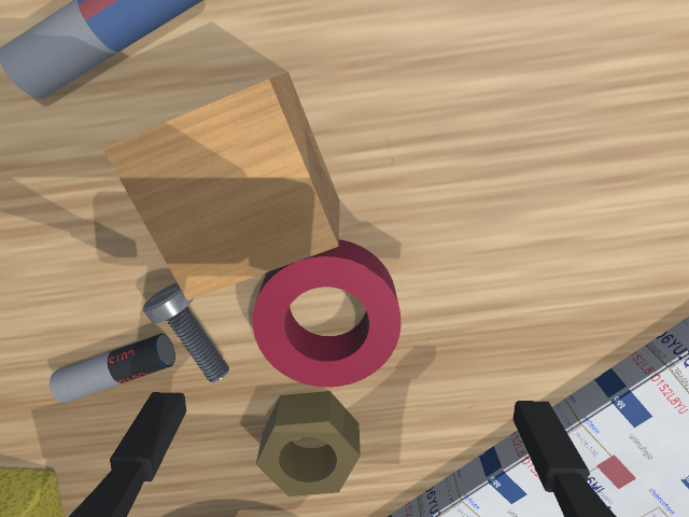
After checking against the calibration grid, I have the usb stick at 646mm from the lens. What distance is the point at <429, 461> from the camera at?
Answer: Maybe 242mm.
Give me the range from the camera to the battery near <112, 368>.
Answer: Maybe 206mm.
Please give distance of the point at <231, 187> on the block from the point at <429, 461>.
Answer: That's roughly 169mm.
